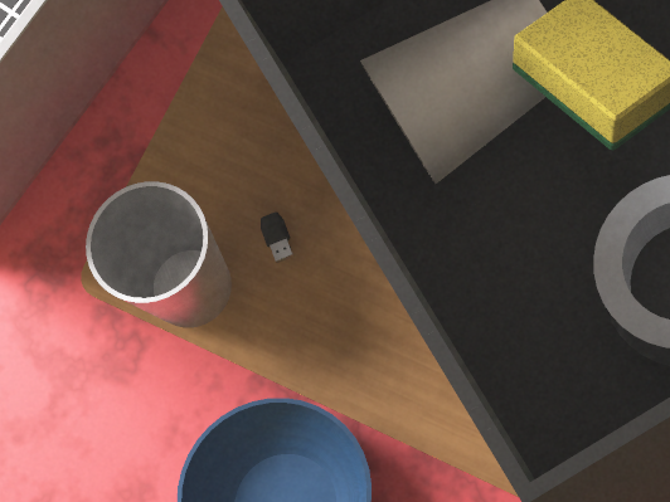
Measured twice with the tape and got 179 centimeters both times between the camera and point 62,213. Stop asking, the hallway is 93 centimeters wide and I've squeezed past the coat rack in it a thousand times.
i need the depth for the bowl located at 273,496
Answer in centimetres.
The camera is separated from the bowl located at 273,496 by 170 centimeters.
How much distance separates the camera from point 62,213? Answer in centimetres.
The z-distance from the camera to point 62,213 is 179 centimeters.
